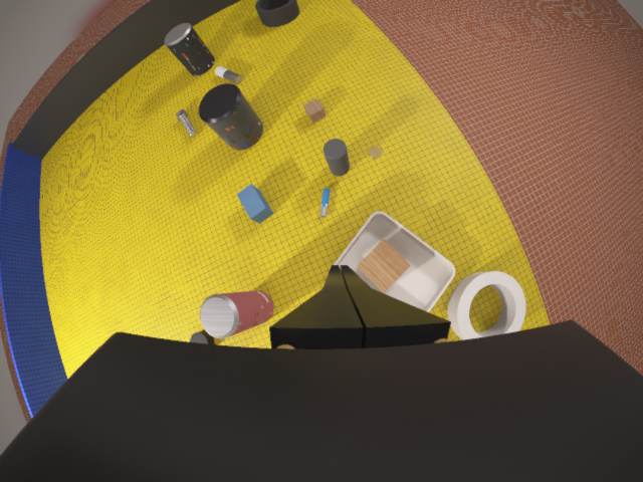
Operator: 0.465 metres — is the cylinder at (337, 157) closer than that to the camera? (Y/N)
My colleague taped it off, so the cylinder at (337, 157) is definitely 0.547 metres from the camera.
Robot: N.
